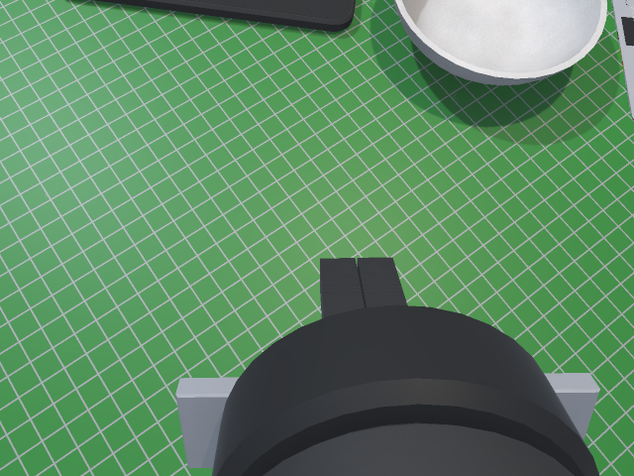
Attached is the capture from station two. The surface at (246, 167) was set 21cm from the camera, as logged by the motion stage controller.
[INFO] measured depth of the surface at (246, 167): 21cm
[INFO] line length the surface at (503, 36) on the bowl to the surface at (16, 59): 21cm
